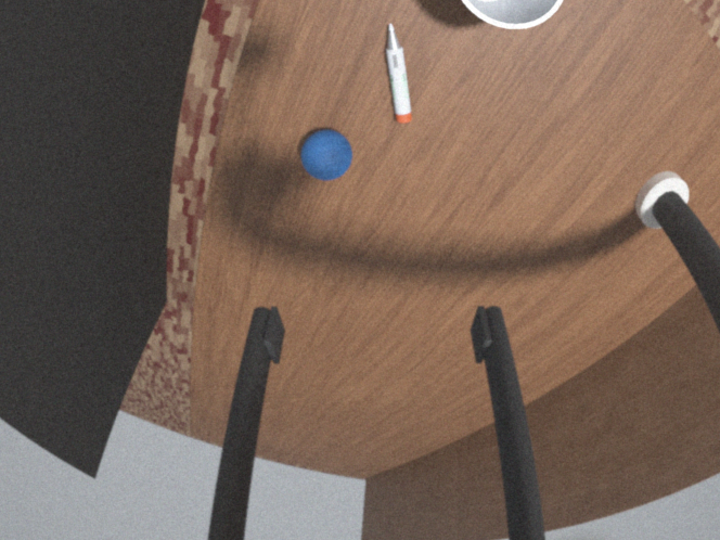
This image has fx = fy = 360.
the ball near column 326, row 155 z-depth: 359 millimeters
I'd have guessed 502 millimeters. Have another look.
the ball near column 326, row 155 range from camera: 359 millimeters
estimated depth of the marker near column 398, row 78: 328 millimeters
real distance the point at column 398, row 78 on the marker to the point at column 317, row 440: 1176 millimeters
